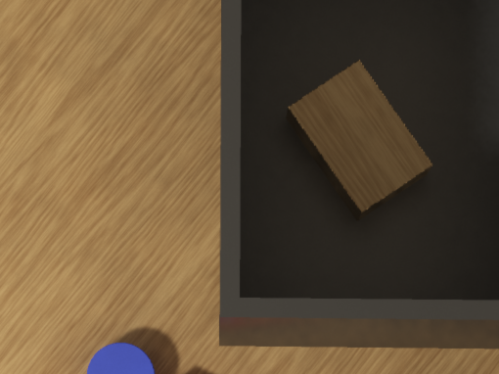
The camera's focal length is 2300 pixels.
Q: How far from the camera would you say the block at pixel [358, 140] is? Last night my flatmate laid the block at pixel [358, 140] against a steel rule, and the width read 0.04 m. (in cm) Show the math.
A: True size ≈ 4.0 cm (as stated)
Endpoints: (319, 167), (396, 113)
Apparent size = √((396 - 319)² + (167 - 113)²) = 94 px
Depth = focal length · true size / apparent size = 2300 · 4.0 / 94 = 97.9 cm
